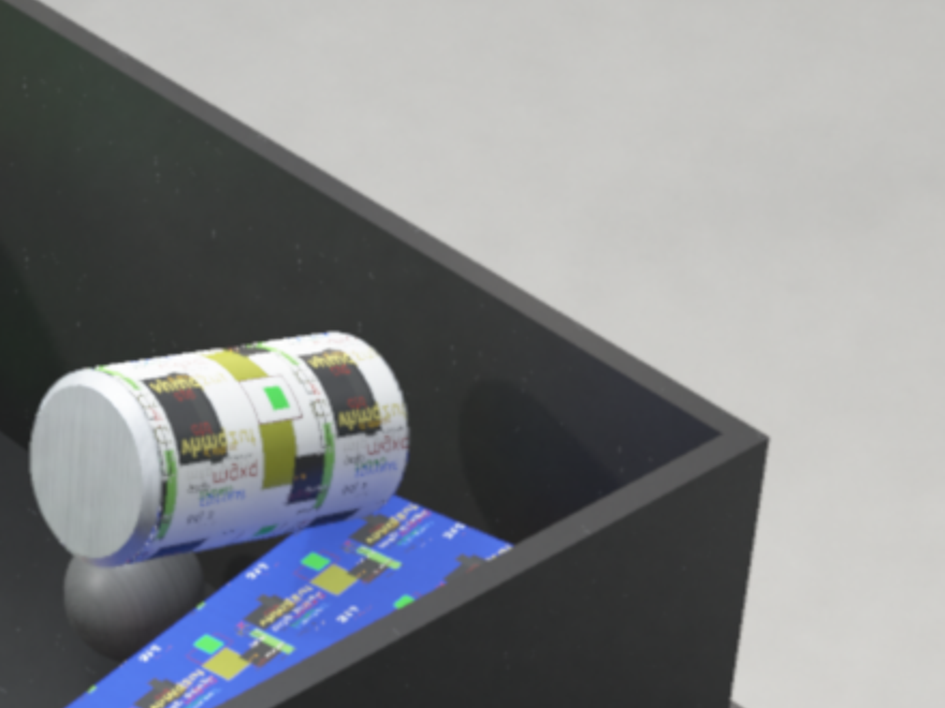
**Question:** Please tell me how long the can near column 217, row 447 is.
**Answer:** 5.2 in

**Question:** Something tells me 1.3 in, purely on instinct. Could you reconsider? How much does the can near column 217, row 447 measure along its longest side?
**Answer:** 5.2 in

